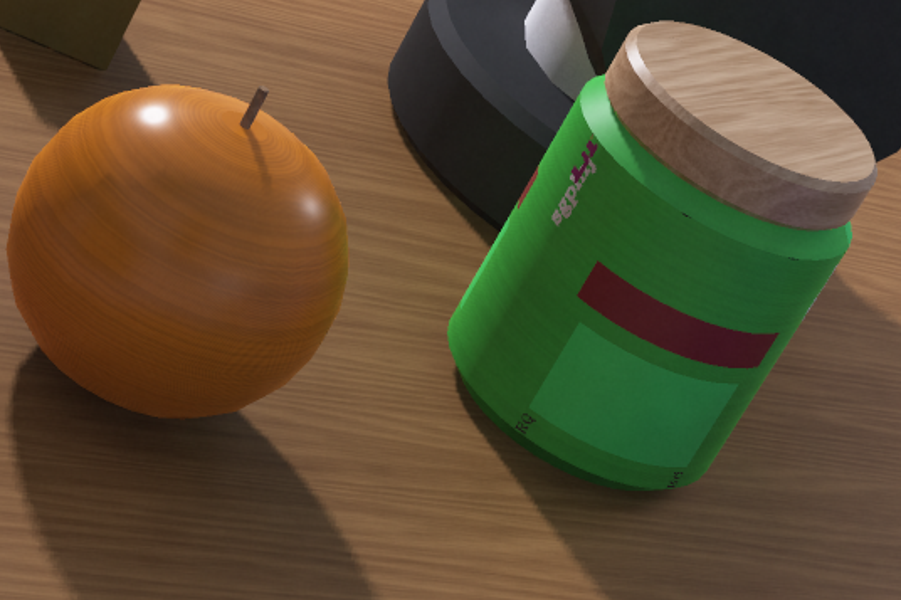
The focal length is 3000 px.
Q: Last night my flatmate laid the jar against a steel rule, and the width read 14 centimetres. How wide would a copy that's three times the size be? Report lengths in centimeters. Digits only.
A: 42
